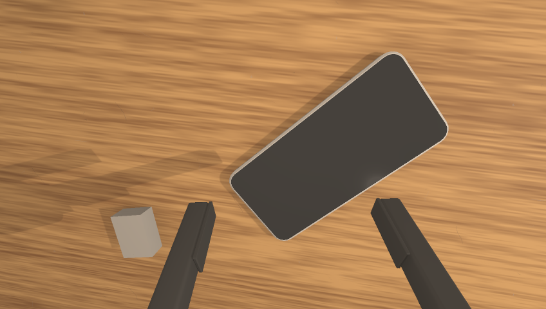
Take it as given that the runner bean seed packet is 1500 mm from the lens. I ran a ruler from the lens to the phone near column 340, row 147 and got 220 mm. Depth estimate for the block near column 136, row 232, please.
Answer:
255 mm.
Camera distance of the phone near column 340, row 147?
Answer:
220 mm.
